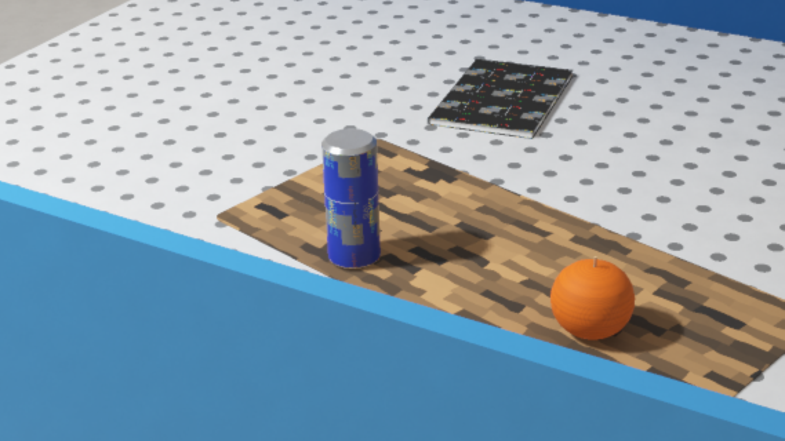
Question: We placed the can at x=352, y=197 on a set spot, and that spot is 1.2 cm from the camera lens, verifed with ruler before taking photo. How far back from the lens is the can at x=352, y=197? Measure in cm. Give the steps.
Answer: 1.2 cm can't be right, so I'll go by the picture.
Real size ≈ 14.0 cm
Edges: (348, 128), (353, 269)
Size in pixels = √((353 − 348)² + (269 − 128)²) = 141 px
Focal length ≈ 1260 px
Depth = focal length × real size ÷ size in pixels = 1260 × 14.0 ÷ 141 = 125.1 cm
